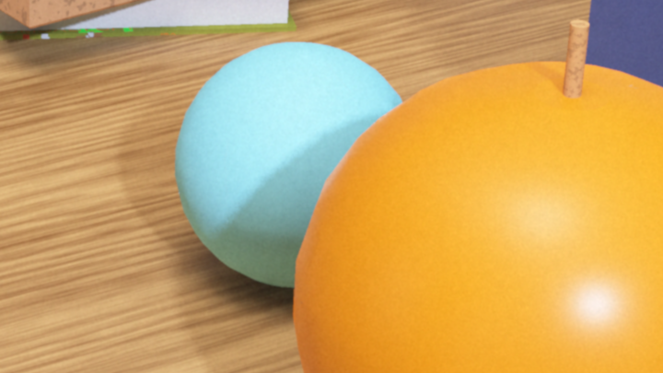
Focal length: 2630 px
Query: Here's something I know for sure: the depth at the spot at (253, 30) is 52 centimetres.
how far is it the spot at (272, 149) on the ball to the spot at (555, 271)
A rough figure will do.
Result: 9 centimetres
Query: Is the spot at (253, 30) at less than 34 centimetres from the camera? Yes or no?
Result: No
